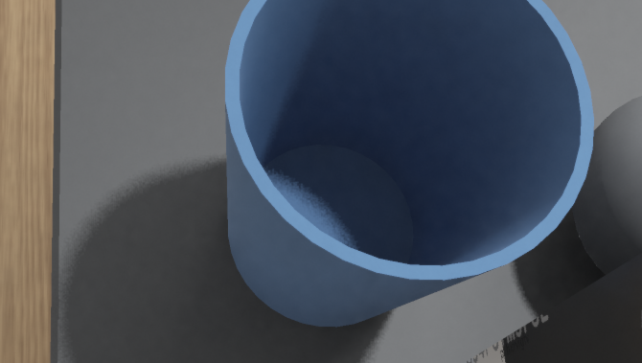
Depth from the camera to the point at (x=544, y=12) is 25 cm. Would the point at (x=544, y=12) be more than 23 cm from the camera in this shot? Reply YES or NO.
YES

